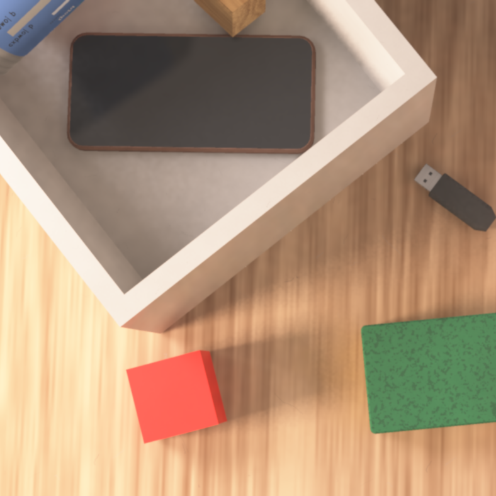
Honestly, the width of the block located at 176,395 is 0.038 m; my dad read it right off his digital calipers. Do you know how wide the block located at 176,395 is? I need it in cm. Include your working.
True size ≈ 3.8 cm (as stated)
There's nothing to calculate: the width is 3.8 cm.
